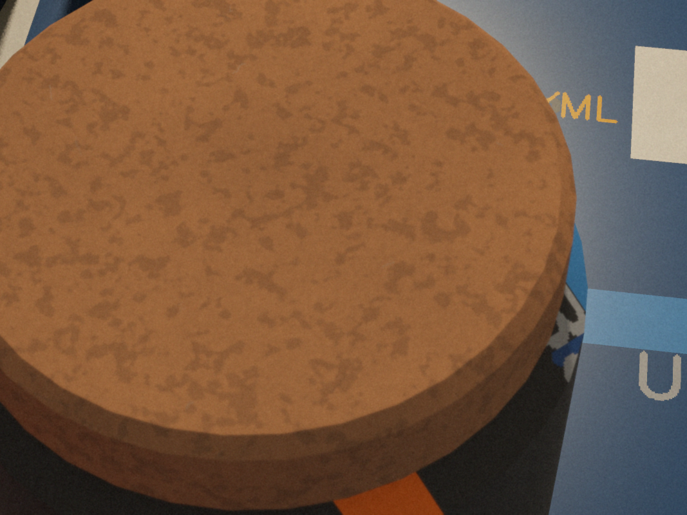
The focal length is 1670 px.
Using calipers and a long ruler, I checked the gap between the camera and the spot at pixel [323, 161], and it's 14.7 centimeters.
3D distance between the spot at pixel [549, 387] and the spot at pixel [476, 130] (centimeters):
2.4
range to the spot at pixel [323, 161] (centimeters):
14.7
